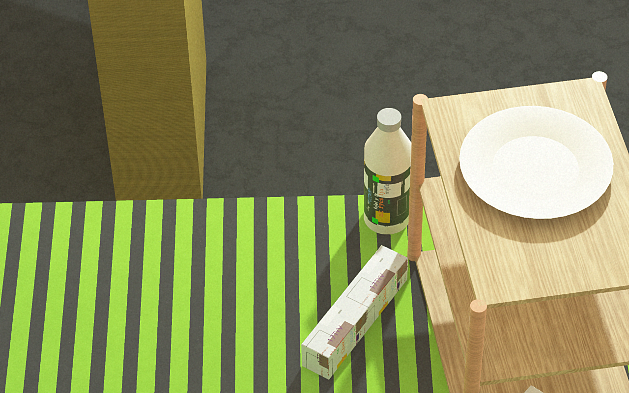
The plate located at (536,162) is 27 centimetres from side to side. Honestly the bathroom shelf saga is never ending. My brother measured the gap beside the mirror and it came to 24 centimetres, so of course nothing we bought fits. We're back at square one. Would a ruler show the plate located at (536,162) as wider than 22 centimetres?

yes

